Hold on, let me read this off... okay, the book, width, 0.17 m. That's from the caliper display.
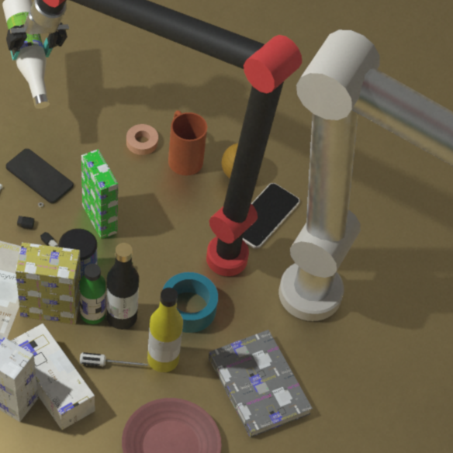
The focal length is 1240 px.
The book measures 0.17 m across.
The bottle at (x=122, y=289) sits 3.01 m from the camera.
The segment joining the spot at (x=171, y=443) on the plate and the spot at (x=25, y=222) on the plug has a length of 0.74 m.
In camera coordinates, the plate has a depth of 3.01 m.
